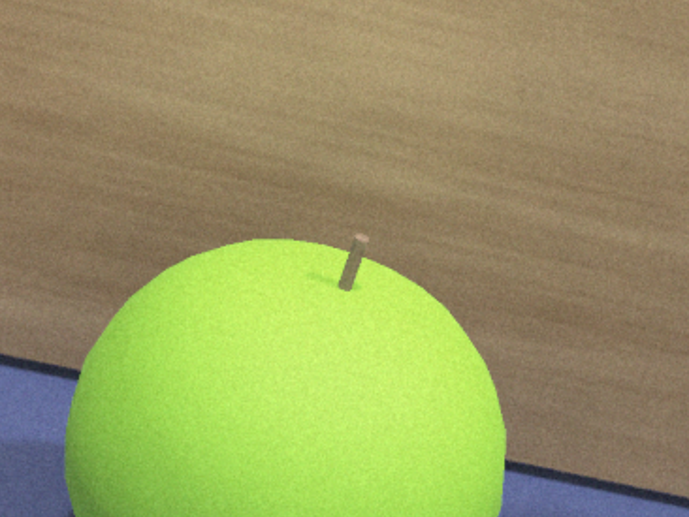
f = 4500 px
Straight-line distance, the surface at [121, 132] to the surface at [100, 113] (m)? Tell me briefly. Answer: Close to 0.006 meters.
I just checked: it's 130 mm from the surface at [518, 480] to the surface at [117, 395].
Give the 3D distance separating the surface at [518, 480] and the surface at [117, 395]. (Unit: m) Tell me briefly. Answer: The stated value is 0.13 meters.
